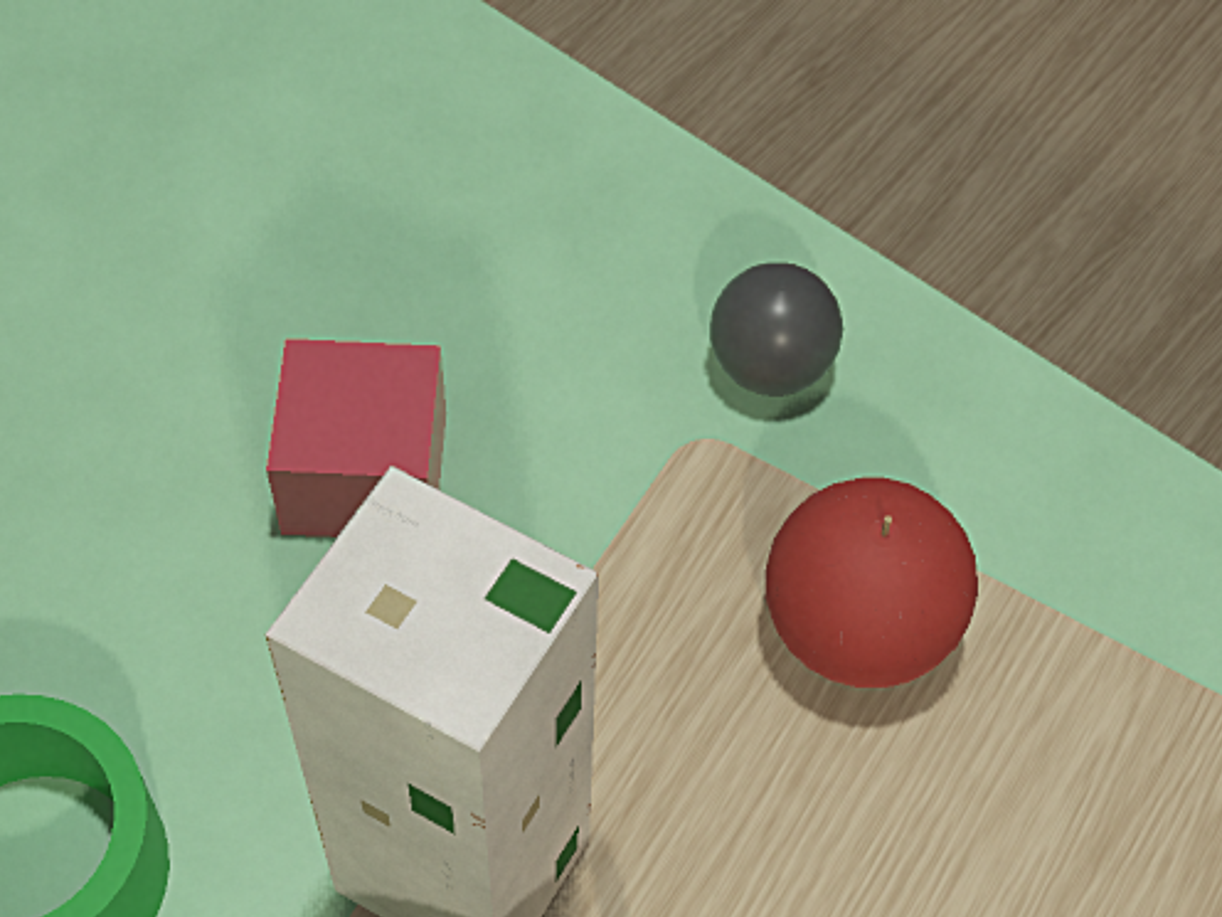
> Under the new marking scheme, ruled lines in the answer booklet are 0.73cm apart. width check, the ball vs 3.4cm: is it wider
yes
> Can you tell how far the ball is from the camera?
80.8cm
